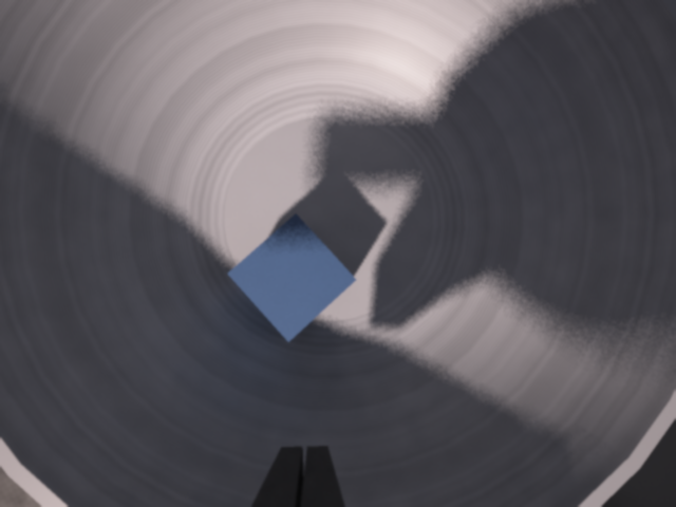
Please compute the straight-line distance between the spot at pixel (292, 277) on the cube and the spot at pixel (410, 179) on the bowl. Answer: 5.9 cm
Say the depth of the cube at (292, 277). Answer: 12.2 cm
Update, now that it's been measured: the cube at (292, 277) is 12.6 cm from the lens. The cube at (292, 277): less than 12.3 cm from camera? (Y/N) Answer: N
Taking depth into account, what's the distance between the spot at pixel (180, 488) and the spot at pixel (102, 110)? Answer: 10.6 cm
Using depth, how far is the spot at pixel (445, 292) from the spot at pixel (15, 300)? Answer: 12.3 cm
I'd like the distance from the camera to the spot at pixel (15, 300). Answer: 10.7 cm
